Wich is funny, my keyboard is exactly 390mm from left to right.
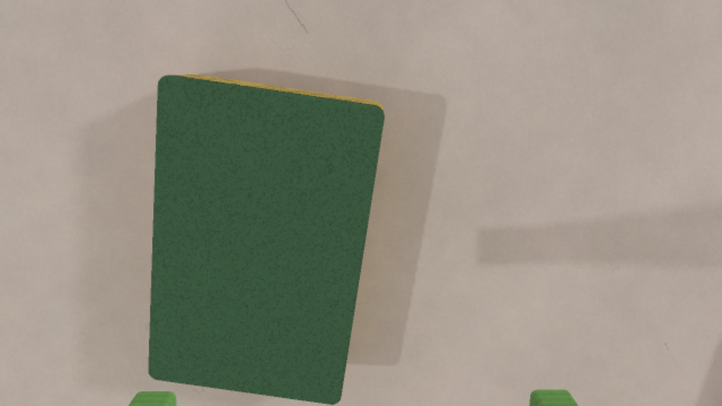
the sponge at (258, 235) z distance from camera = 173mm
